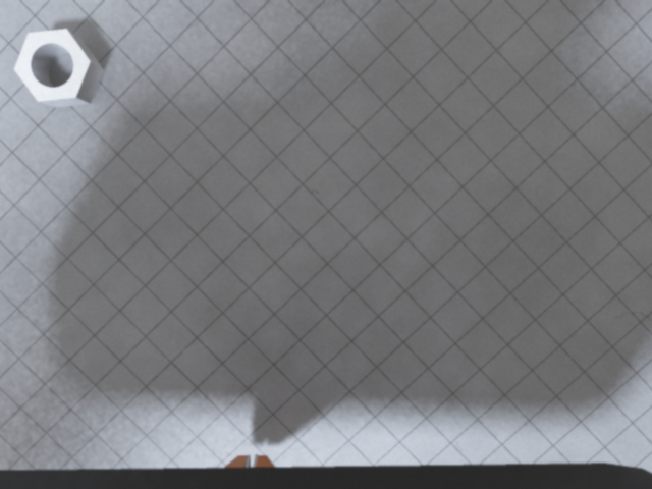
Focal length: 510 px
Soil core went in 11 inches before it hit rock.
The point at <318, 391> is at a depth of 5.4 inches.
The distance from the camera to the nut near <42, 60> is 4.8 inches.
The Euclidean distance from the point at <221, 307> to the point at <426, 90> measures 3 inches.
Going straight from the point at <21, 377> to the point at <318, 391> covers 3.2 inches.
